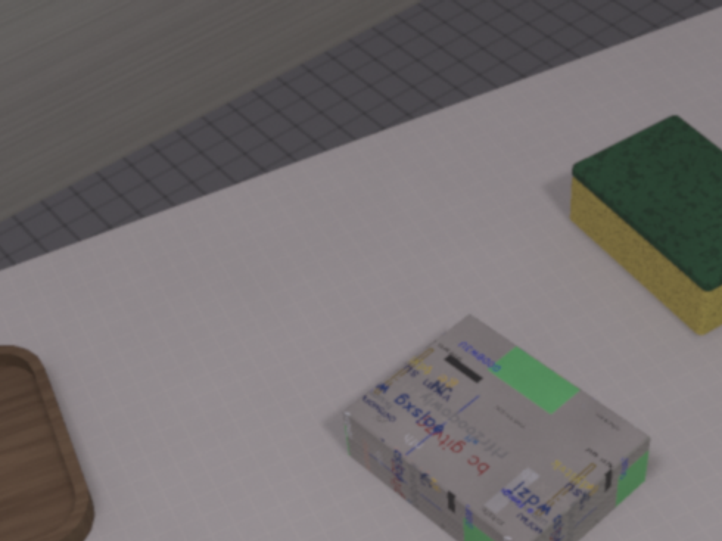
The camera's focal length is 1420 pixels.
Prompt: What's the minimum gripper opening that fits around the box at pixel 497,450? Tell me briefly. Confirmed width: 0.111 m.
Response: 0.111 m wide.

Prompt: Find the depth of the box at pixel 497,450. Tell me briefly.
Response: It's 0.602 m away.

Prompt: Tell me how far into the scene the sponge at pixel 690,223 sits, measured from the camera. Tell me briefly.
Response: 0.673 m.

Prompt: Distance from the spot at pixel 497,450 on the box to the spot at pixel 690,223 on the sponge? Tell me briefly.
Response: I get 0.161 m.

